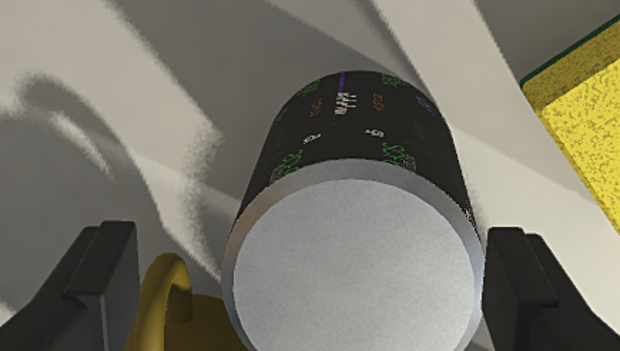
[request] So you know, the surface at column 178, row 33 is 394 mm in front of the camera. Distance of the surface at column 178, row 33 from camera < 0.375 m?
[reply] No
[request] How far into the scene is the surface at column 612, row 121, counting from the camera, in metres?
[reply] 0.349 m
